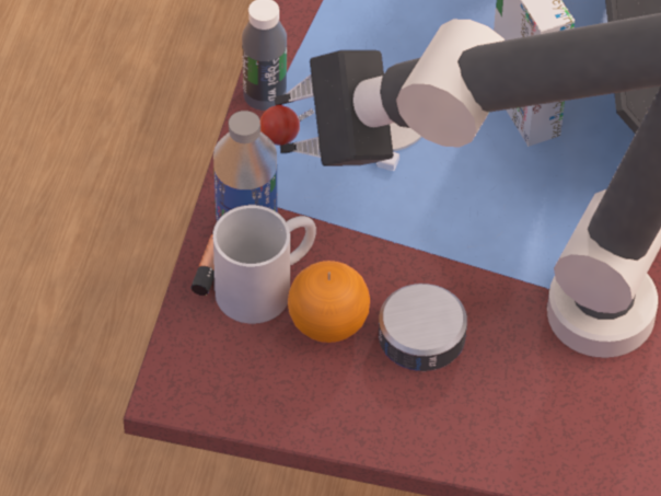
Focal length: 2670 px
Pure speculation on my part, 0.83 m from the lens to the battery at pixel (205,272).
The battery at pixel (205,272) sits 2.62 m from the camera.
